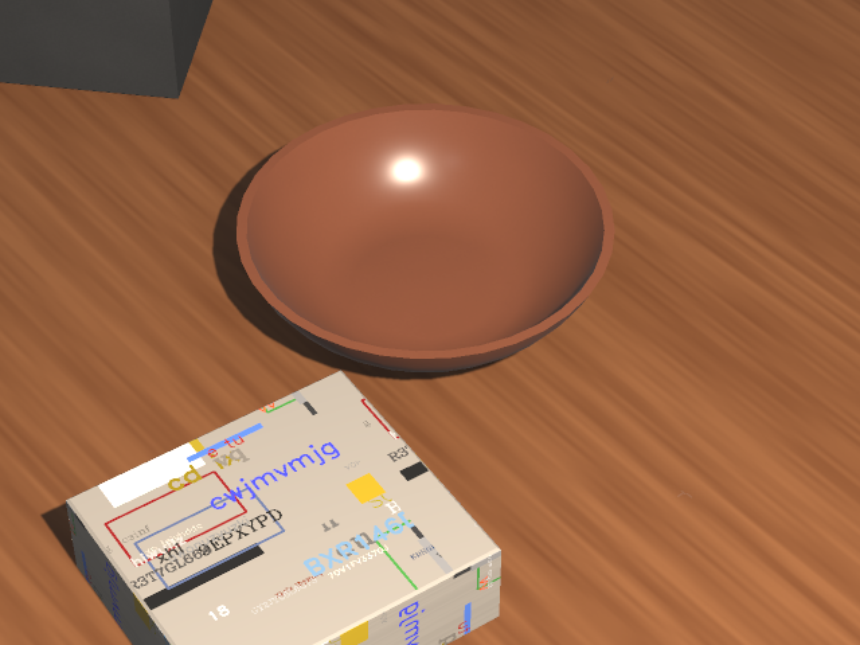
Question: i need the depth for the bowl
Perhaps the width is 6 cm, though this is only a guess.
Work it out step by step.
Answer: True size ≈ 10.9 cm
Endpoints: (237, 237), (613, 237)
Apparent size = 613 − 237 = 376 px
Focal length ≈ 2250 px
Distance = focal length × true size ÷ apparent size = 2250 × 10.9 ÷ 376 = 65.2 cm
